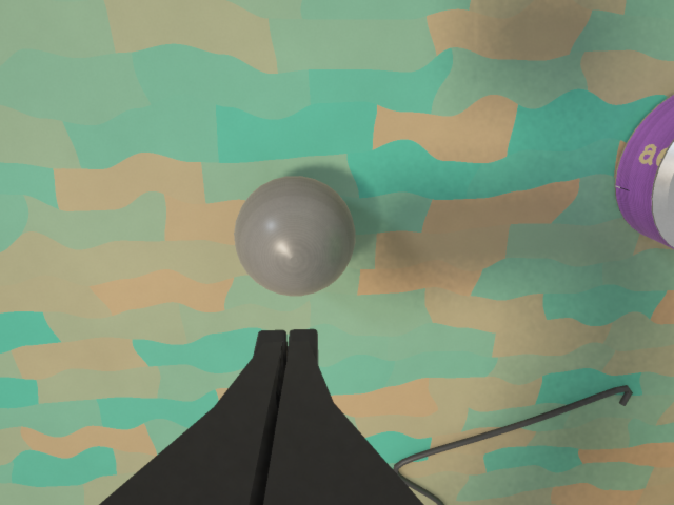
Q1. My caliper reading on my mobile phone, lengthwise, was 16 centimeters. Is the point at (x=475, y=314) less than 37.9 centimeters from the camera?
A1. Yep

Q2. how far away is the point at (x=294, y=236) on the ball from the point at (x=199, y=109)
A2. 8.5 centimeters

